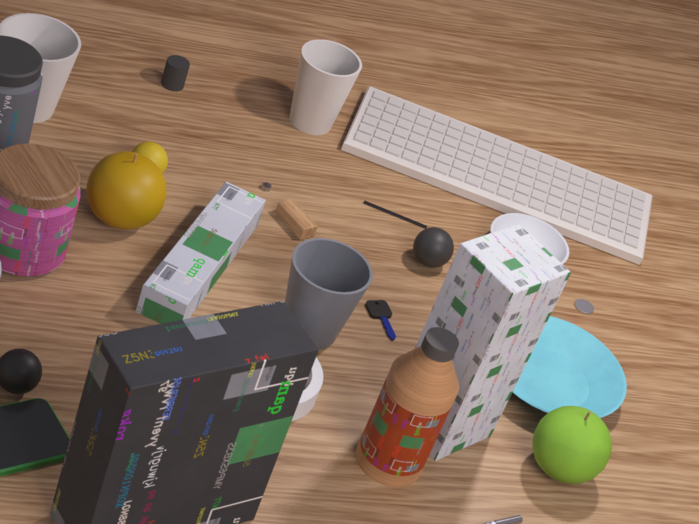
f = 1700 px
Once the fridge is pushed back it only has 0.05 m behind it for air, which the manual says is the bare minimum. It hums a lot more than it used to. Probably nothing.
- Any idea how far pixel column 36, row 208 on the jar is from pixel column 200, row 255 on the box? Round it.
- Approx. 0.2 m
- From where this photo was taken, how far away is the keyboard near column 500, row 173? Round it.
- Approx. 1.9 m
